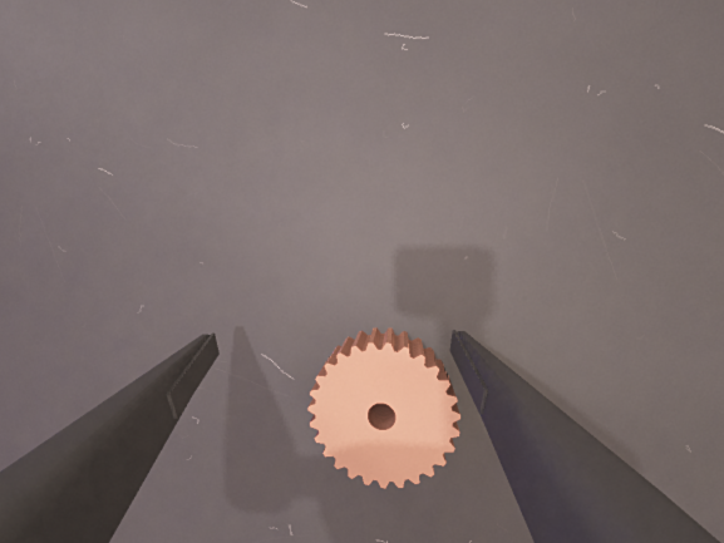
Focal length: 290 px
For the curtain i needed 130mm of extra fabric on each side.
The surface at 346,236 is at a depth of 117mm.
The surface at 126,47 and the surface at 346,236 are 125mm apart.
